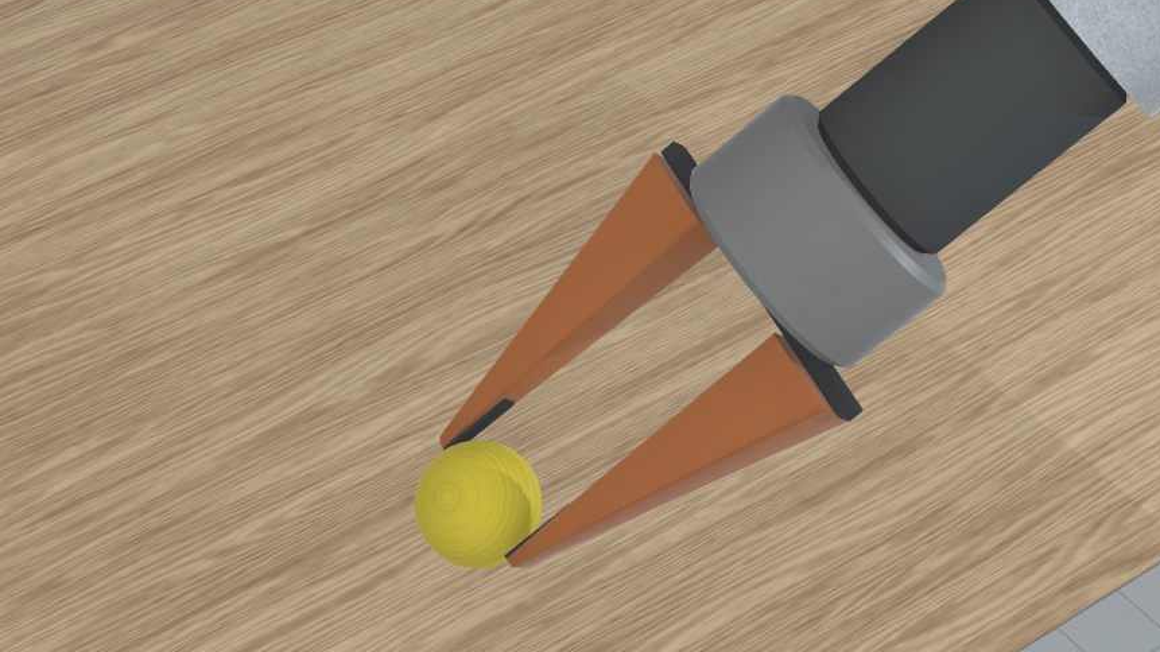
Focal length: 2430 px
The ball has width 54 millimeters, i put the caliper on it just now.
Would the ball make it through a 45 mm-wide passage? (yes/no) no
